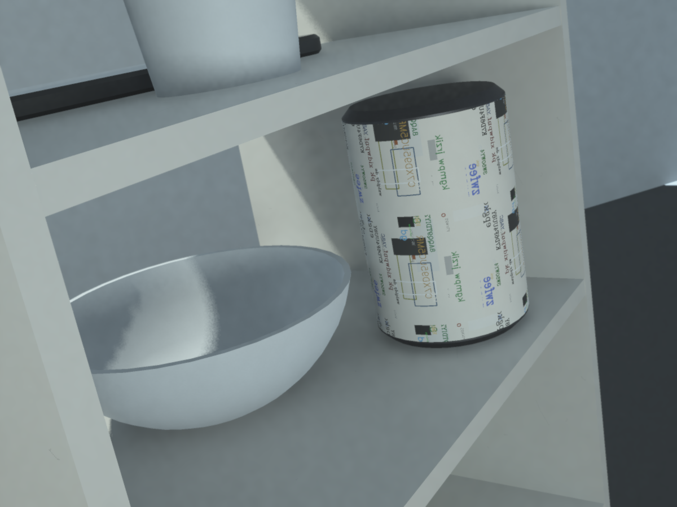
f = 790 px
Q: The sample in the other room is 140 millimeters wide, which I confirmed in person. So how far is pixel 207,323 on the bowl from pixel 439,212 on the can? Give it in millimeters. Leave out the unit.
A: 137
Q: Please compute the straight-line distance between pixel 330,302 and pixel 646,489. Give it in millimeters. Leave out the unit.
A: 1960
